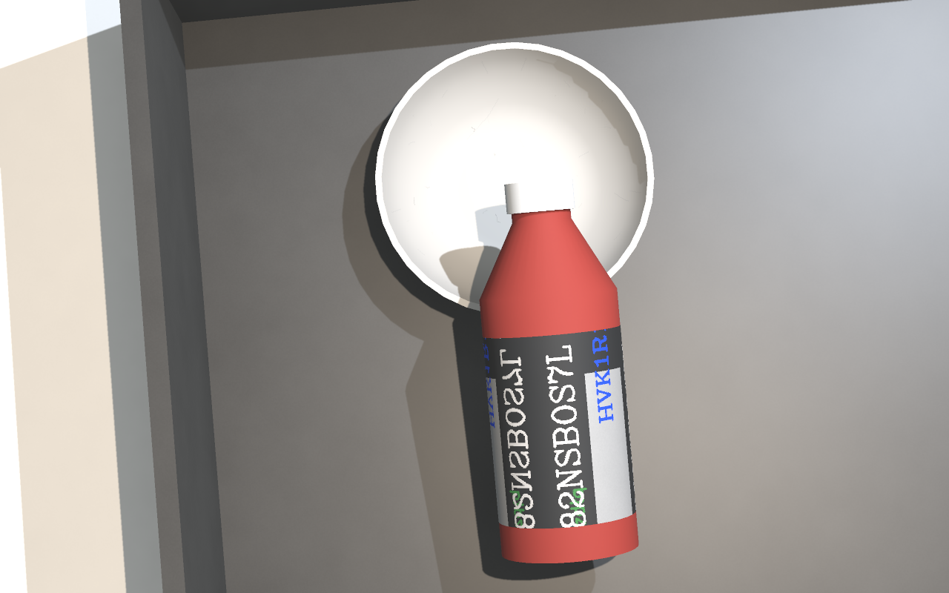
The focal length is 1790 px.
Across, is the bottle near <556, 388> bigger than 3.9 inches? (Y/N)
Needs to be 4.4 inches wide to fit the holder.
N
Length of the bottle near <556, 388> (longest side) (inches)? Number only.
6.4
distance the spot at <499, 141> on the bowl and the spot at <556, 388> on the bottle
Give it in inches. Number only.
6
